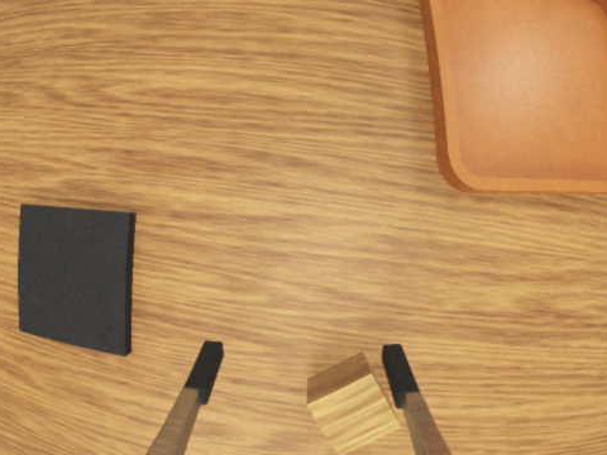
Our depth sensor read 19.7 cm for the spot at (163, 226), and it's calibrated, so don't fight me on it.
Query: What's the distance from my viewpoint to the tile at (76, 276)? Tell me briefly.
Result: 19 cm.
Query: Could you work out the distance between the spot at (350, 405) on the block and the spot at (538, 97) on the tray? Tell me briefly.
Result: Straight line: 19.3 cm.
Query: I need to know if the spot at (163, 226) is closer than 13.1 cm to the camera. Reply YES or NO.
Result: NO
